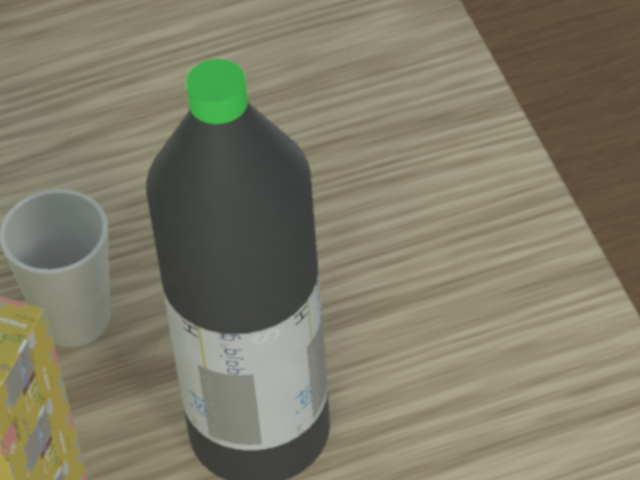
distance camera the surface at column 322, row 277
Roughly 1365 mm from the viewpoint.

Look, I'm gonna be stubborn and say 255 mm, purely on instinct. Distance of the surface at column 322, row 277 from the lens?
About 1365 mm.

